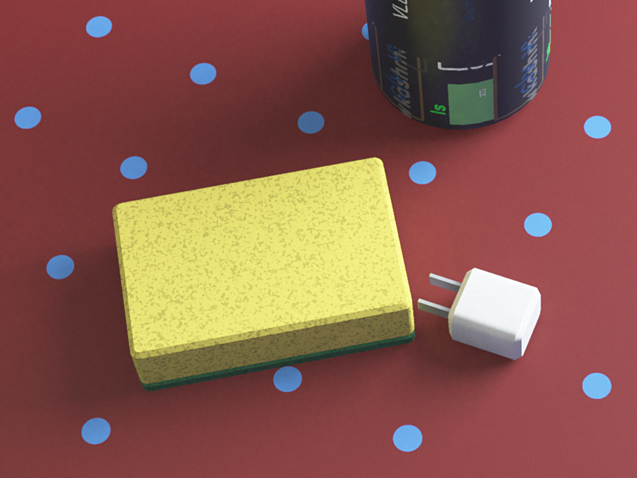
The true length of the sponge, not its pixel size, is 0.112 m.
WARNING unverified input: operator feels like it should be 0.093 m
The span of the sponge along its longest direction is 0.112 m.
